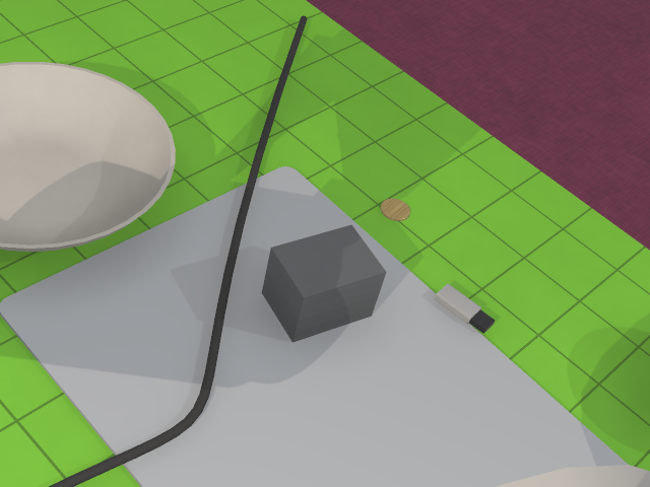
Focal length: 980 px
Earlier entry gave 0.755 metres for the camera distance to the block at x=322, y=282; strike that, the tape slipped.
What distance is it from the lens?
About 0.59 metres
